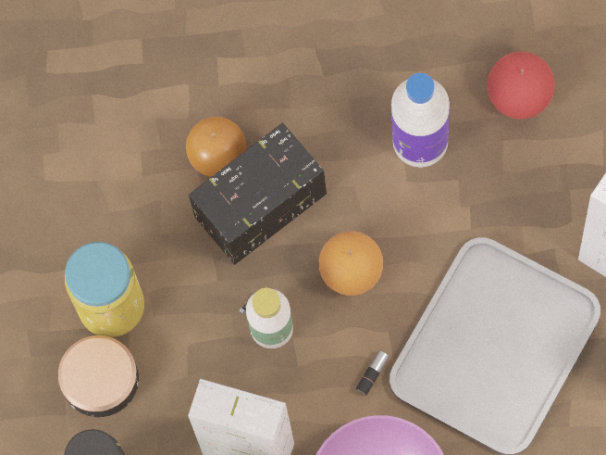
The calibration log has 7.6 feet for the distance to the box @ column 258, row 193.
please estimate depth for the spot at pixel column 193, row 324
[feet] The camera is 7.7 feet from the spot at pixel column 193, row 324.
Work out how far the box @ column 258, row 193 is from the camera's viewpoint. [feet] It's 7.6 feet away.
